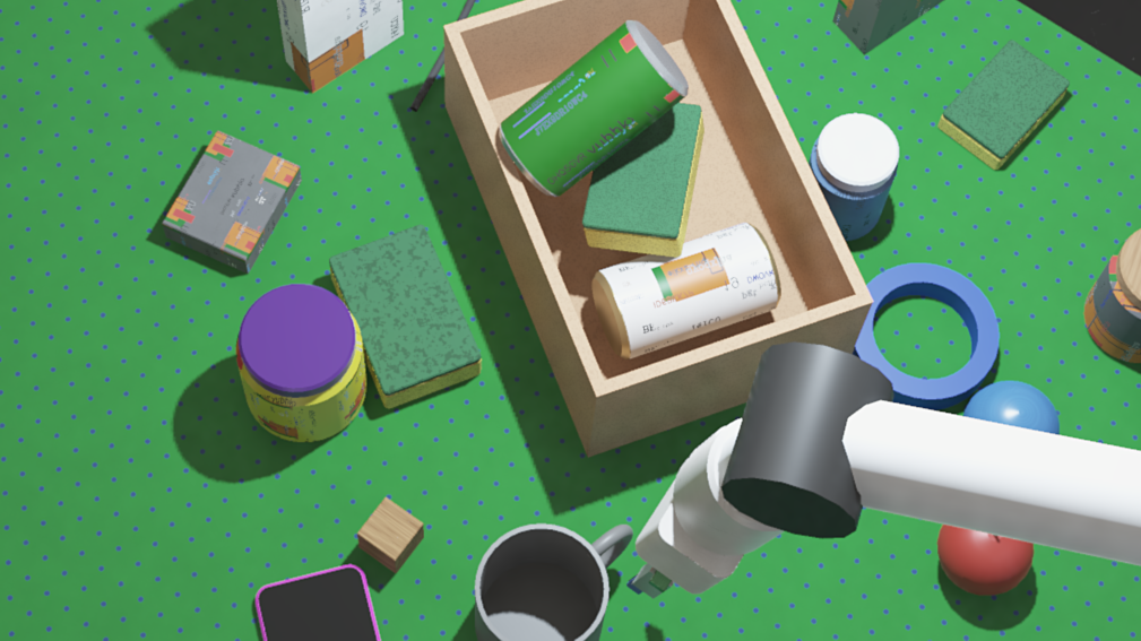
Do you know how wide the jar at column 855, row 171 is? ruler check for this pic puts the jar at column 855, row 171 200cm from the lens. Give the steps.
Distance ~ 200.0 cm, as given
Edges: (821, 190), (898, 154)
Apparent size = sqrt((898 - 821)**2 + (190 - 154)**2) = 85 px
Focal length ~ 2240 px
Physical size = distance * apparent size / focal length = 200.0 * 85 / 2240 = 7.6 cm
